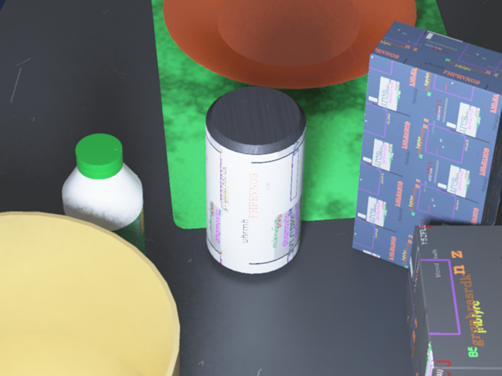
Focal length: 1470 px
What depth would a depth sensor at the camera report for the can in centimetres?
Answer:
95.2 centimetres
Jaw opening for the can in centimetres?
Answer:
6.4 centimetres
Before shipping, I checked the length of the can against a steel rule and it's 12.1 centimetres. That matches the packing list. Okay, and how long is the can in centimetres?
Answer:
12.1 centimetres
